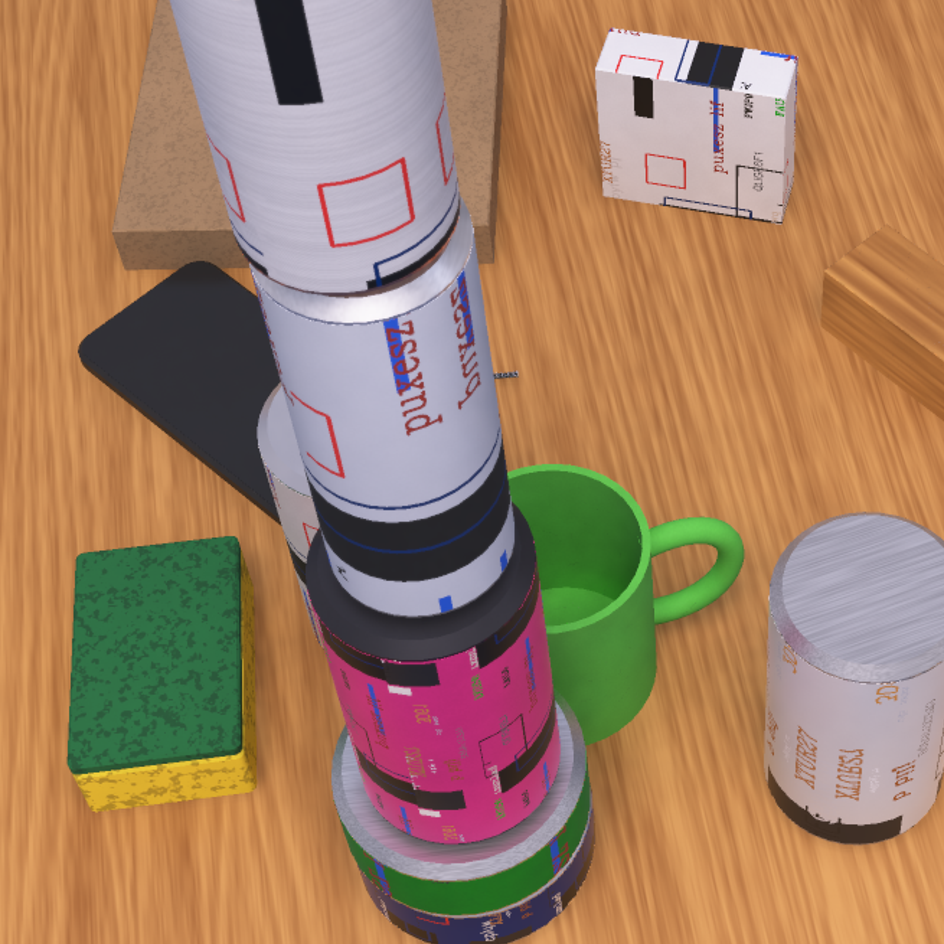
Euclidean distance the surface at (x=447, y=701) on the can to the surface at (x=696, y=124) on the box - 37 cm.
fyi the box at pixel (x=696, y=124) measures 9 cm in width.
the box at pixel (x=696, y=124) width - 9 cm.
